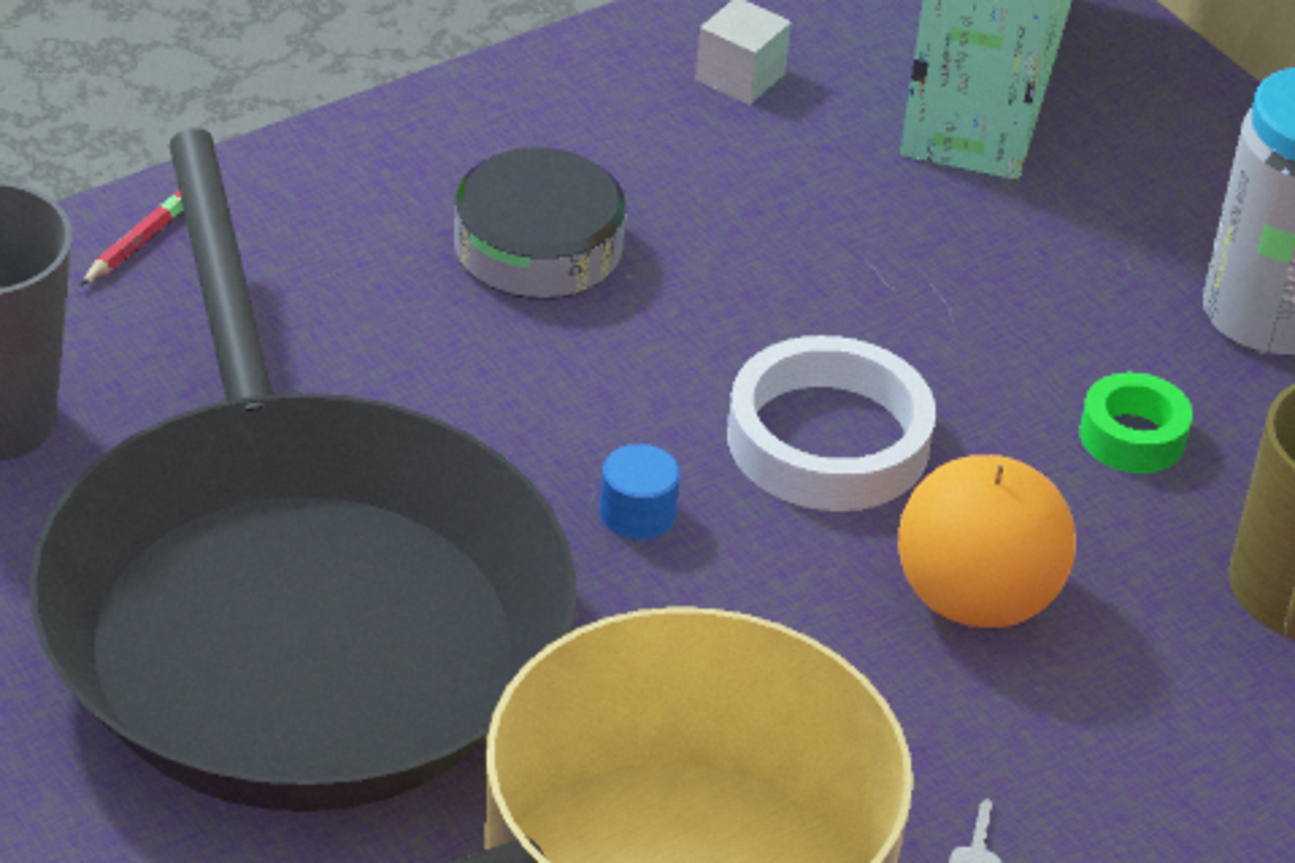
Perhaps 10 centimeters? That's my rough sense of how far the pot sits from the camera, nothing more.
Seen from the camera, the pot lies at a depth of 153 centimeters.
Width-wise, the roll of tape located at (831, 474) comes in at 10 centimeters.
